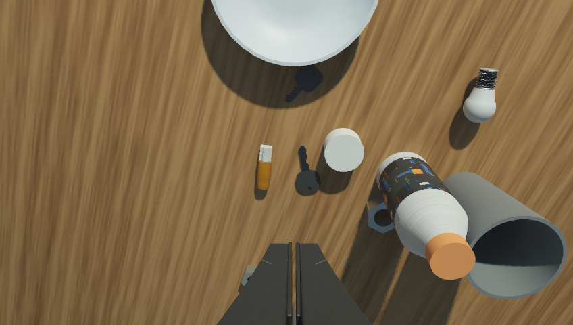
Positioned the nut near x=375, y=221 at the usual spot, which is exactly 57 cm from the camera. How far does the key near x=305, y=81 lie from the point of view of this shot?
Around 51.5 cm.
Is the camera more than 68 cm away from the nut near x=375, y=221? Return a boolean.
False
